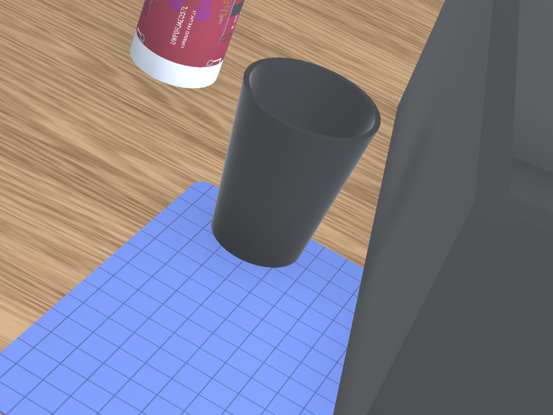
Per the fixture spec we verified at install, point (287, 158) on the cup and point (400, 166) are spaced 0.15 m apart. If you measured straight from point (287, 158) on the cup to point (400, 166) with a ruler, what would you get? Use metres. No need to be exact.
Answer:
0.15 m
